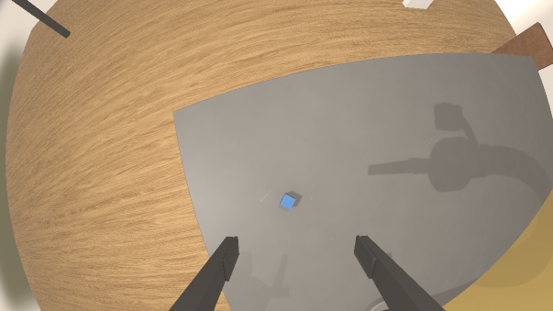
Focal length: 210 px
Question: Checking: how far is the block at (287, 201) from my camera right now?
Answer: About 35.1cm.

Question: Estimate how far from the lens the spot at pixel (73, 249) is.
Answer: Roughly 119.5cm.

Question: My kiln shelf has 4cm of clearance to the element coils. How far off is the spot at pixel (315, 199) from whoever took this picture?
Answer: It's about 37cm away.

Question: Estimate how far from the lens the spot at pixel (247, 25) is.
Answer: That's 134cm.

